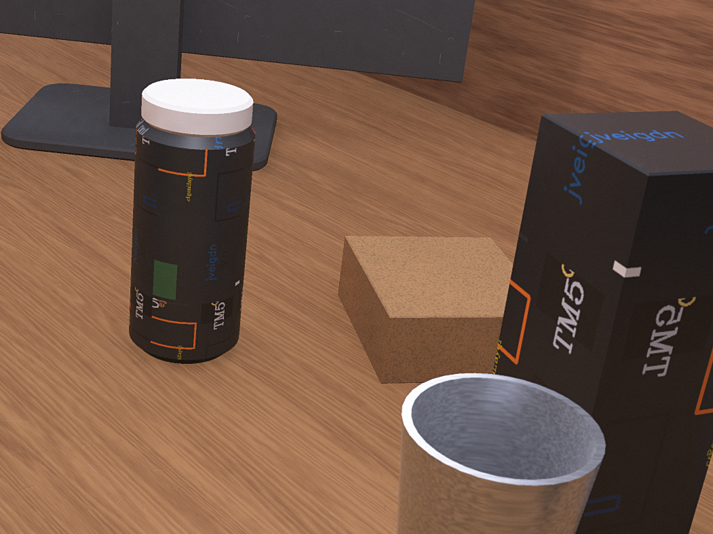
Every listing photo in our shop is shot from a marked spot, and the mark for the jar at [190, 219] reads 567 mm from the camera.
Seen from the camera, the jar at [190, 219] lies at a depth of 567 mm.
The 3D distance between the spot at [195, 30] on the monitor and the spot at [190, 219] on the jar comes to 399 mm.
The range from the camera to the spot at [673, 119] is 453 mm.
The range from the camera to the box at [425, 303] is 615 mm.
